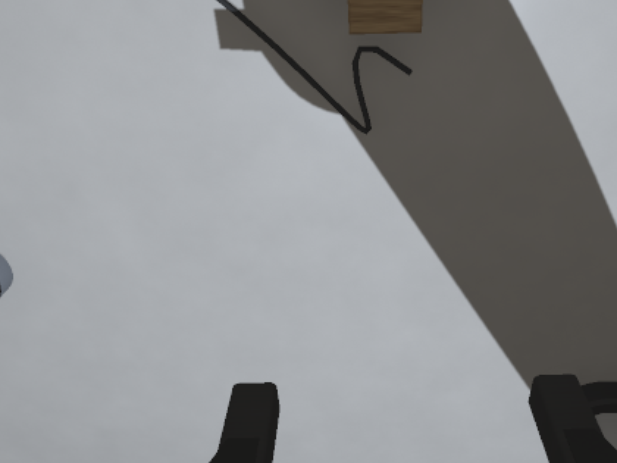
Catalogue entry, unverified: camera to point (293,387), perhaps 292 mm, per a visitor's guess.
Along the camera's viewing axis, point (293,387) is 465 mm out.
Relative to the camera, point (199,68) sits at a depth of 308 mm.
